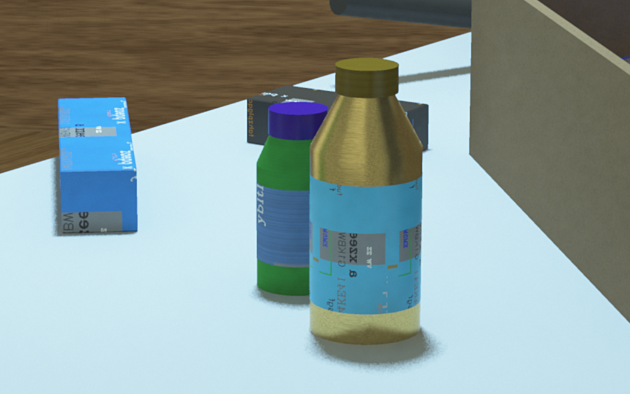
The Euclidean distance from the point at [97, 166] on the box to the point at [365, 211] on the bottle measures 9.7 inches.
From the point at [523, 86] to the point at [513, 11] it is 1.8 inches.
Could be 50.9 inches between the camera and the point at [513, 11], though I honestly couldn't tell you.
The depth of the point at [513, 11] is 53.7 inches.
